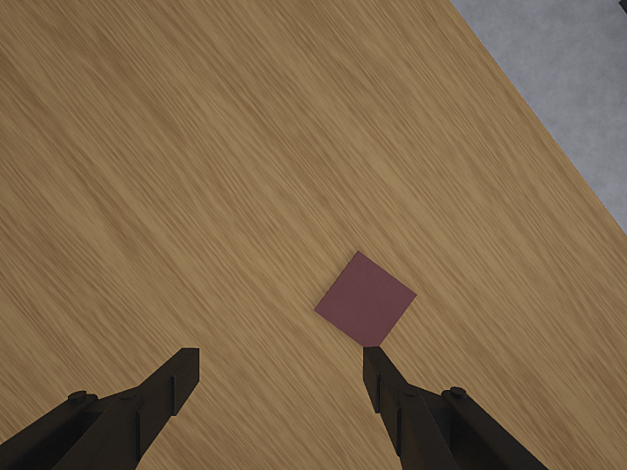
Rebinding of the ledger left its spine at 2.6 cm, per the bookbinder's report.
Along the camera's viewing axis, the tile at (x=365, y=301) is 22 cm out.
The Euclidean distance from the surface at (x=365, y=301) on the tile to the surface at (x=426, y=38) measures 20 cm.
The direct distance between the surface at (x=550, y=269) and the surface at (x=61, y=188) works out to 37 cm.
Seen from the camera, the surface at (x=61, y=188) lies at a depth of 21 cm.
